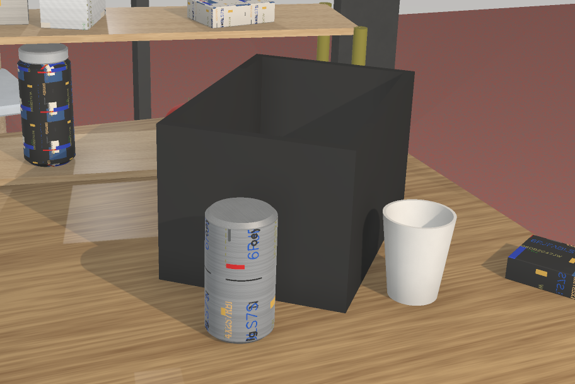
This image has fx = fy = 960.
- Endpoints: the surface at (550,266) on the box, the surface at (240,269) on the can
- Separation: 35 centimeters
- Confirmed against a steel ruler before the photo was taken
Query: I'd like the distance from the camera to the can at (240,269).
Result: 86.4 centimeters
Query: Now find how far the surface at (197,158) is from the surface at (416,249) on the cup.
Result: 23.3 centimeters
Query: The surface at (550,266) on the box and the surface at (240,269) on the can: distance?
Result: 35 centimeters
